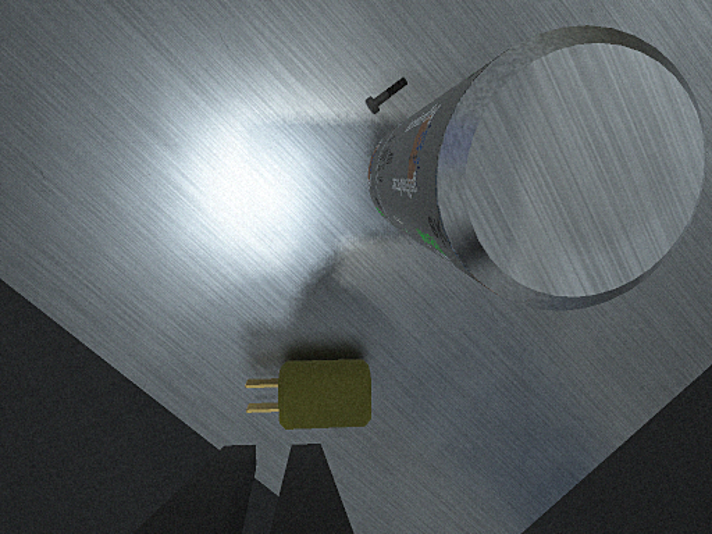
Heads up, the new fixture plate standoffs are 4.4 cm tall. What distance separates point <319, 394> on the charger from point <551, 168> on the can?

~15.2 cm

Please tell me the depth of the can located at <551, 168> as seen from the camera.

~7.9 cm

